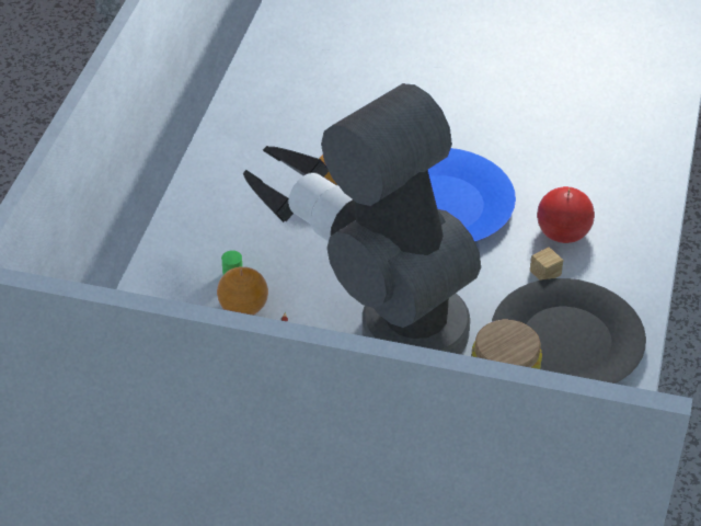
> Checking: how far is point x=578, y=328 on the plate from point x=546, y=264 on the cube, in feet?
0.3 ft
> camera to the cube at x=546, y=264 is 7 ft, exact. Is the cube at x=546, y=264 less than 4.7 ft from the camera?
no
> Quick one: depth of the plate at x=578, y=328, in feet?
6.8 ft
